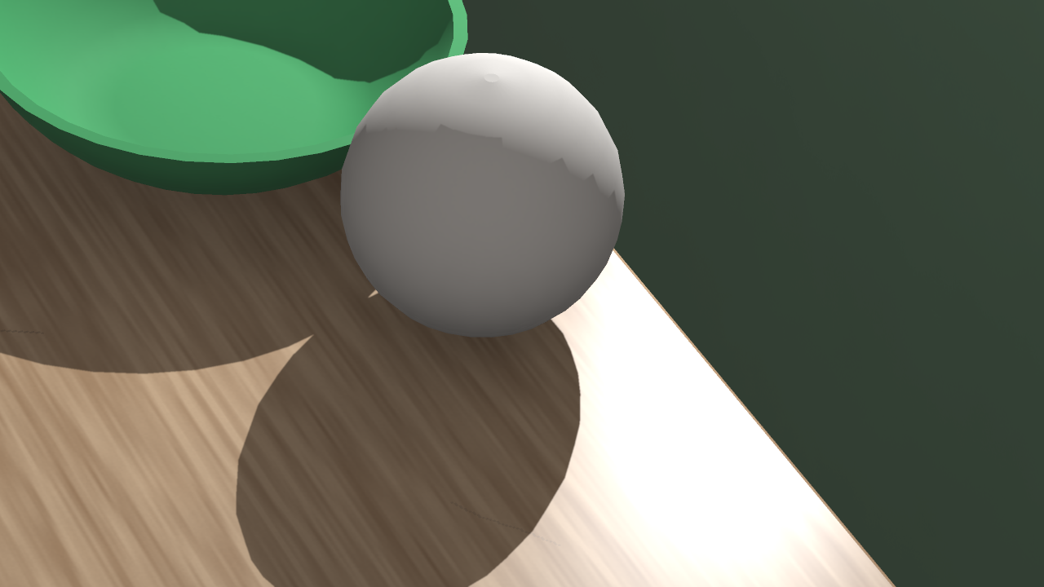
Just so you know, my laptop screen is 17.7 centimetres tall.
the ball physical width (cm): 5.6
